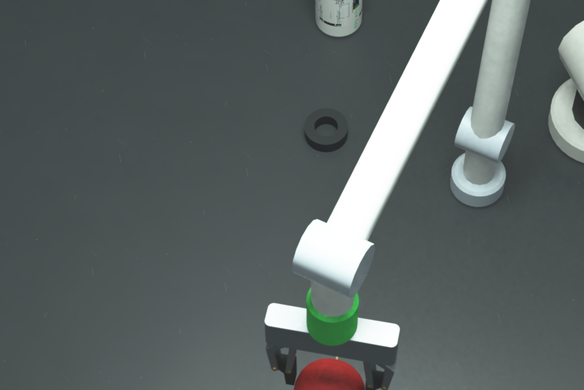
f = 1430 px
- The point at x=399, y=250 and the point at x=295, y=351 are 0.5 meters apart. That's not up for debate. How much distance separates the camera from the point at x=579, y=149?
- 2.2 meters from the camera.
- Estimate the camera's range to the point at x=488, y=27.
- It's 1.9 meters away.
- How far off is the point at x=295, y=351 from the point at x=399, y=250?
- According to the information above, 0.5 meters.
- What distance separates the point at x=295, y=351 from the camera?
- 1.7 meters from the camera.
